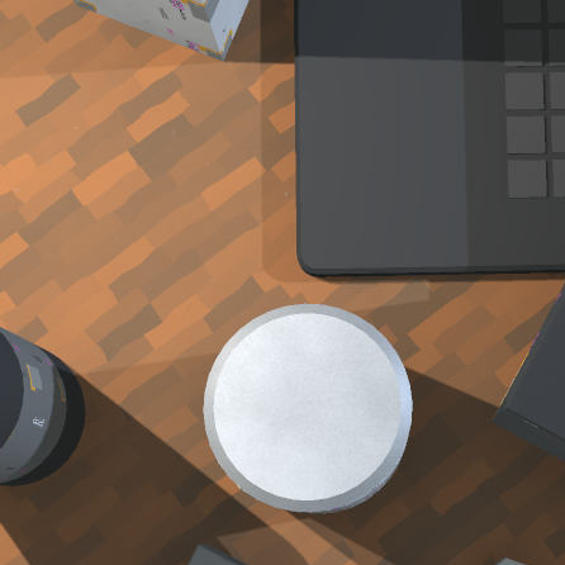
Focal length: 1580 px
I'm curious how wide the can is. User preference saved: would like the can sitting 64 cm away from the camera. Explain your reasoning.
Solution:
Distance ≈ 55.9 cm
Opposite edges: (207, 382), (408, 433)
Apparent size = sqrt((408 - 207)^2 + (433 - 382)^2) = 207 px
True size = distance * apparent size / focal length = 55.9 * 207 / 1580 = 7.3 cm
